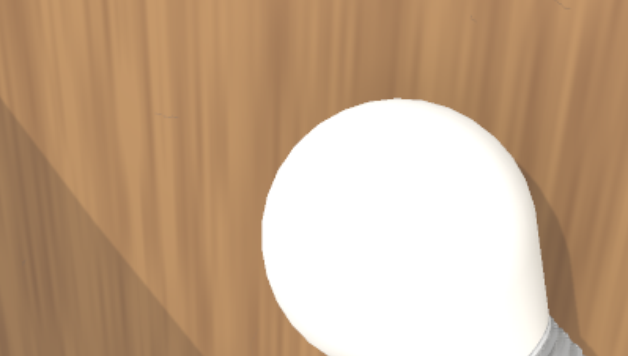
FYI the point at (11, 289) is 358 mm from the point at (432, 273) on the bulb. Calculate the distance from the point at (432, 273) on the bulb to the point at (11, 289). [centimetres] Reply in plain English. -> It's 35.8 cm.
